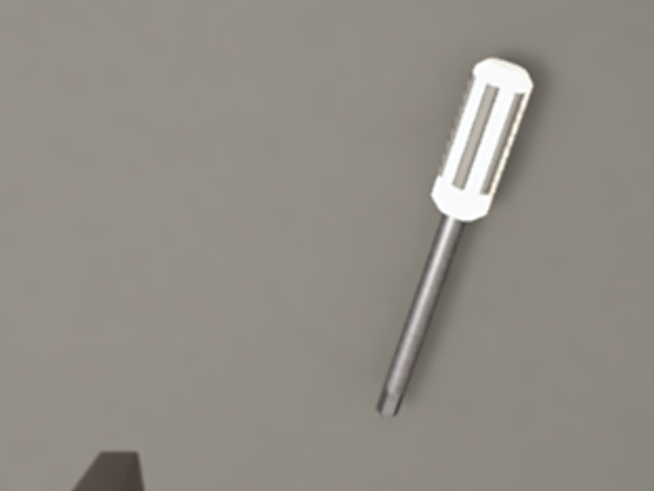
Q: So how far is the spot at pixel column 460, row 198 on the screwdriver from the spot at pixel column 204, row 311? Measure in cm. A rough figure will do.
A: 10 cm
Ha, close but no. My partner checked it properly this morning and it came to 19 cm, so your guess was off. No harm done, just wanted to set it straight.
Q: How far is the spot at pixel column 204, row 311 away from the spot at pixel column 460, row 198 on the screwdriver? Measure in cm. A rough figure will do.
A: 19 cm
